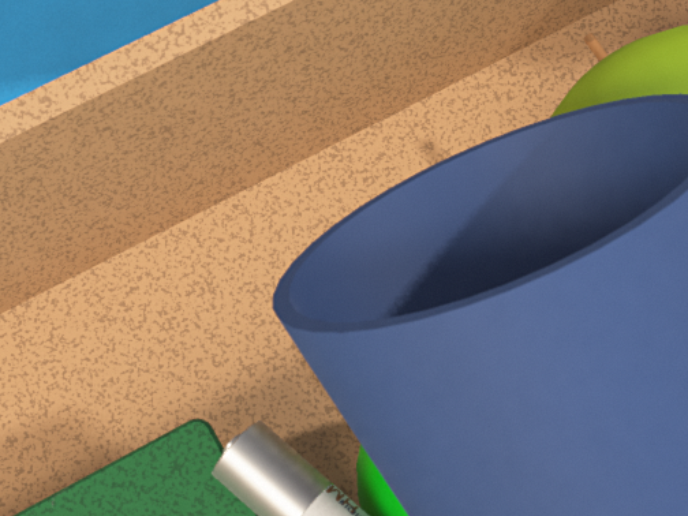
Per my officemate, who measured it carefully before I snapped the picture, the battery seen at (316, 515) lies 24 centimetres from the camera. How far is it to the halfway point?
12 centimetres
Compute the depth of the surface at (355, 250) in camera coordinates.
about 22 centimetres
